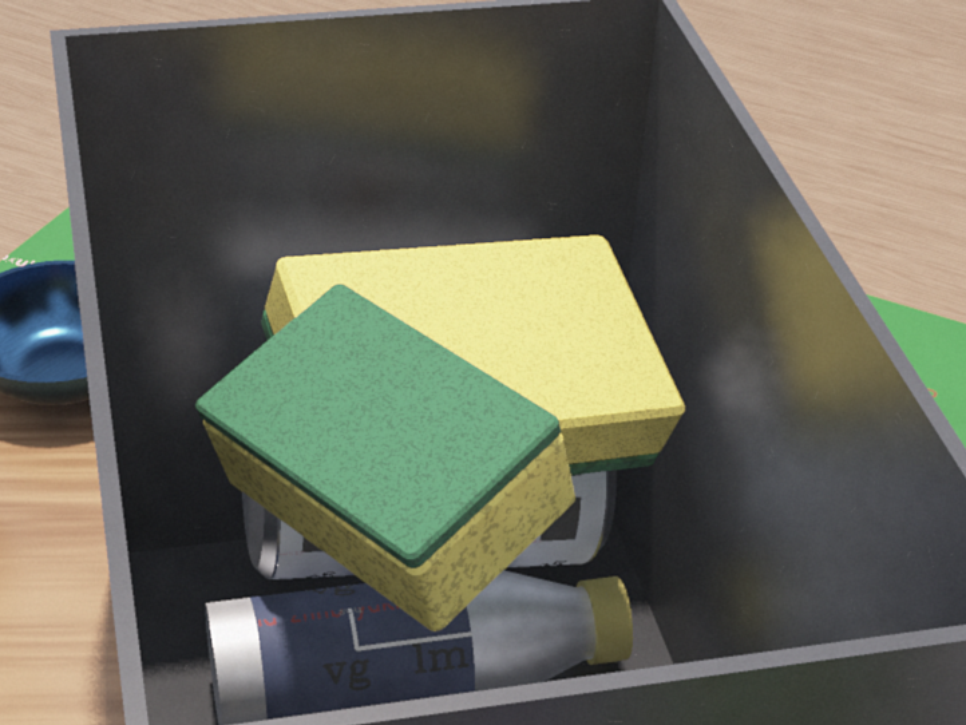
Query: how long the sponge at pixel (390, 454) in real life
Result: 0.092m or so.
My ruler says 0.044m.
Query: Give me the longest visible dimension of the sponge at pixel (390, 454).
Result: The answer is 0.044m.
